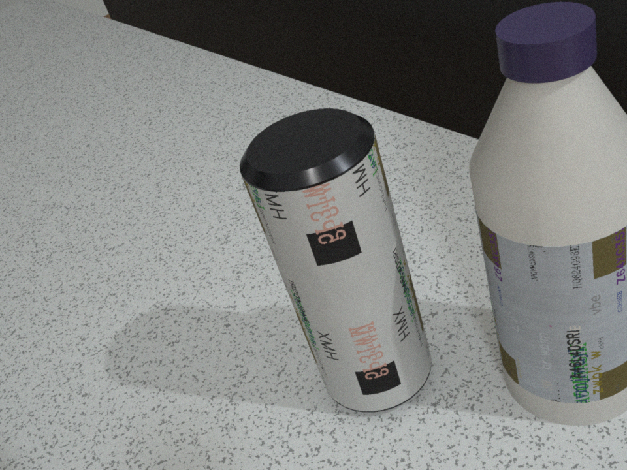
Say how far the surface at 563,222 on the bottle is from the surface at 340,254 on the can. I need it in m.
It comes to 0.081 m.
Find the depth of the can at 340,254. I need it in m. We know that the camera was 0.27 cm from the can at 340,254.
That 0.27 cm doesn't fit this picture. I'd estimate 0.27 m.
